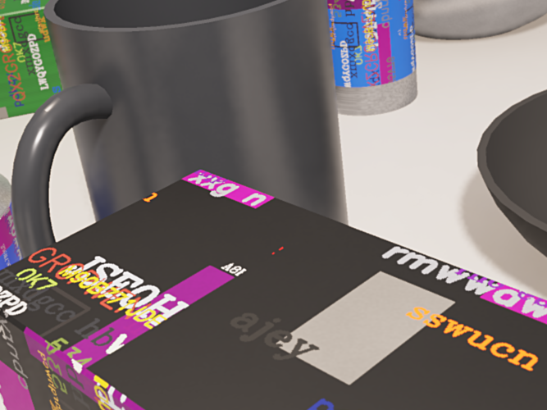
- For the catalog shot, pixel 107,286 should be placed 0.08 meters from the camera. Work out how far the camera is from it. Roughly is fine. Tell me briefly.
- Roughly 0.18 meters from the viewpoint.
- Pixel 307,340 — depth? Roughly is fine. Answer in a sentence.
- Pixel 307,340 sits about 0.16 meters away.
